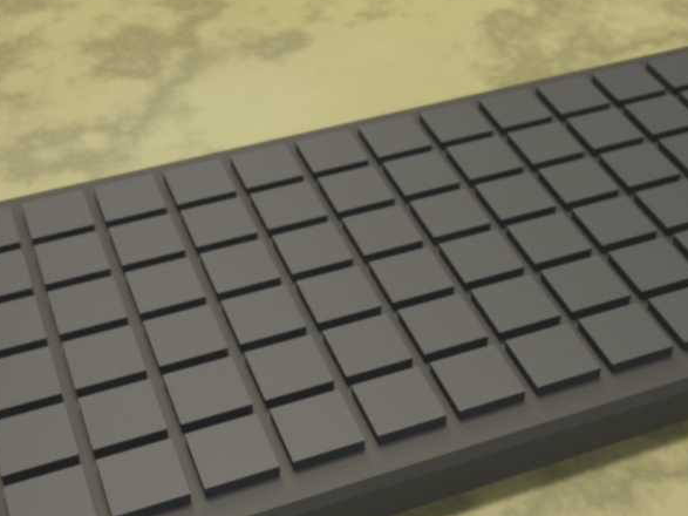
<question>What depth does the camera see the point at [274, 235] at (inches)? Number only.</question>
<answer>13.1</answer>
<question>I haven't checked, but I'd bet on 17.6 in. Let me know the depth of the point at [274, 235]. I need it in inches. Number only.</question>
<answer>13.1</answer>
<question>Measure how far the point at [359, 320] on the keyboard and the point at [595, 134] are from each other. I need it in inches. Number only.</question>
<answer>3.9</answer>
